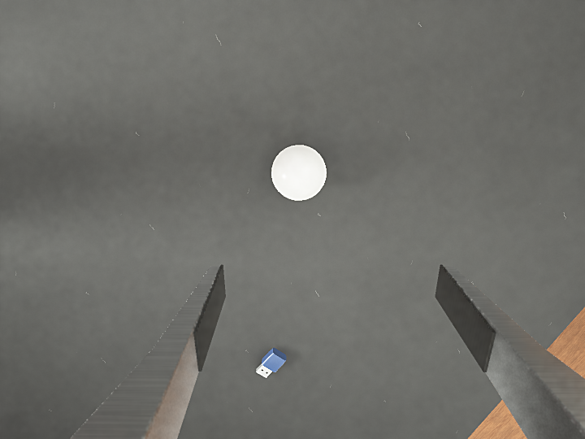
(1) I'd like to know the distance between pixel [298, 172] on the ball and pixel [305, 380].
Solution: about 22.4 centimeters
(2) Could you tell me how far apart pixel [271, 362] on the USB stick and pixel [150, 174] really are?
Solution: about 20 centimeters
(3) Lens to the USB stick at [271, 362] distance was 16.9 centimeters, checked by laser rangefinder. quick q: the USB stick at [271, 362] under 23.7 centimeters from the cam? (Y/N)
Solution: Y
